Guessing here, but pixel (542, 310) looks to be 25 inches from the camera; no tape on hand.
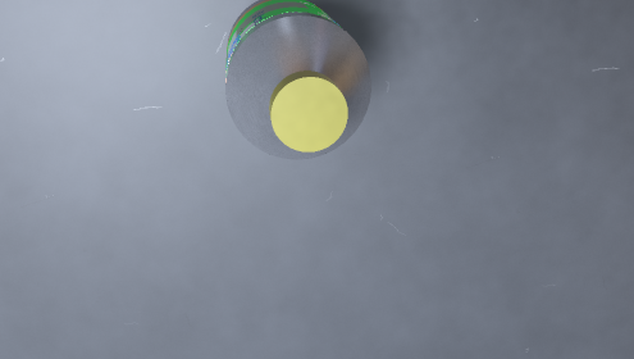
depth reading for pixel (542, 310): 20 inches
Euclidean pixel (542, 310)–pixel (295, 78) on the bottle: 12 inches
